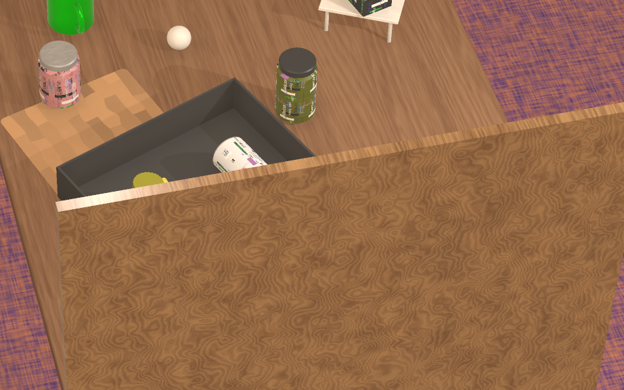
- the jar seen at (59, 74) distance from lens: 4.43 m
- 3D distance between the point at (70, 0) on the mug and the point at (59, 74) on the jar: 0.2 m
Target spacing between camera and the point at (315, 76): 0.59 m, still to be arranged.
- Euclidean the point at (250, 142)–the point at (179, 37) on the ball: 0.27 m
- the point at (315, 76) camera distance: 4.43 m
